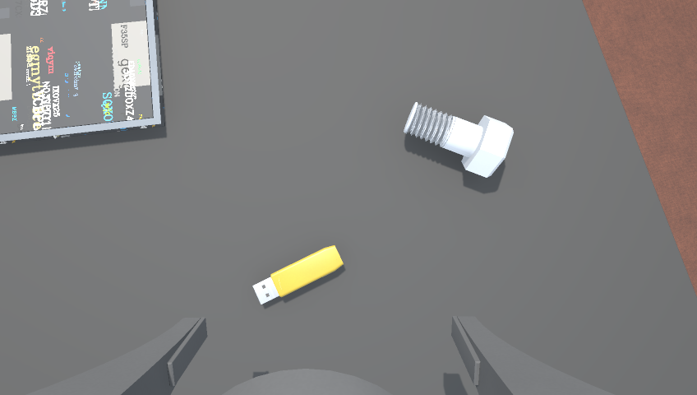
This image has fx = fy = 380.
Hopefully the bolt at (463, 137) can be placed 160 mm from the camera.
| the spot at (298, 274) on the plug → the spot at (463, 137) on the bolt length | 123 mm |
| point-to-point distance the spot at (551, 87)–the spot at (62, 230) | 319 mm |
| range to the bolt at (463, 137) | 217 mm |
